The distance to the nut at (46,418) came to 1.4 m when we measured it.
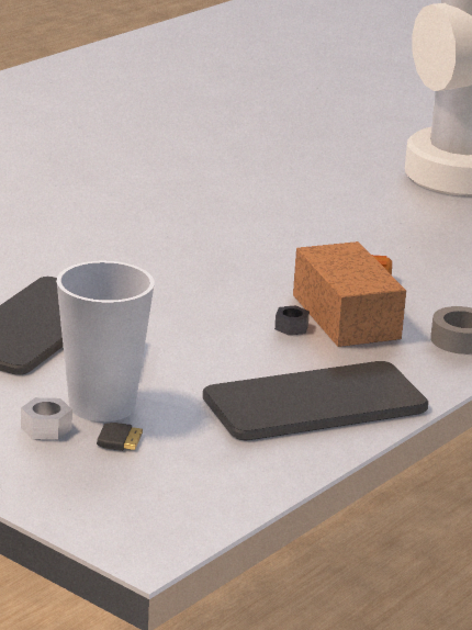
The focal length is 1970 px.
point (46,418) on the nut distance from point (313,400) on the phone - 0.2 m
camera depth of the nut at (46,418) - 1.4 m
